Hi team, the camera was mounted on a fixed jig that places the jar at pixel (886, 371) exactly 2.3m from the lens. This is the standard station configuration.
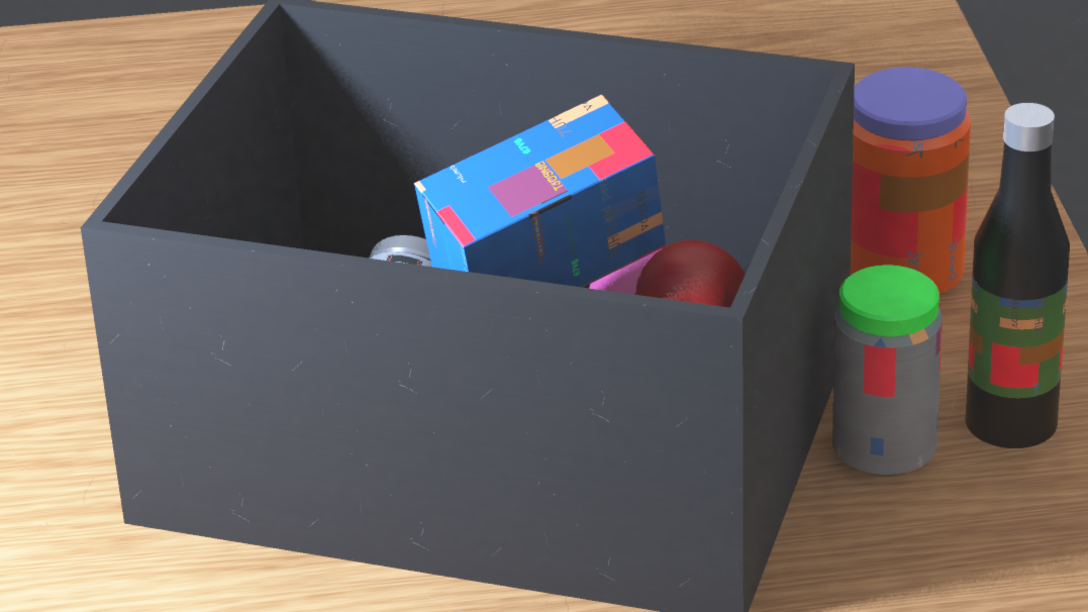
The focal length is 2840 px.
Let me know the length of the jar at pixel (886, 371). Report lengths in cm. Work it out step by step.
Distance ≈ 230.0 cm (from the question)
Edges: (885, 476), (889, 266)
Span in the image = sqrt((889 - 885)^2 + (476 - 266)^2) = 210 px
Actual span = distance * span in the image / focal length = 230.0 * 210 / 2840 = 17.0 cm
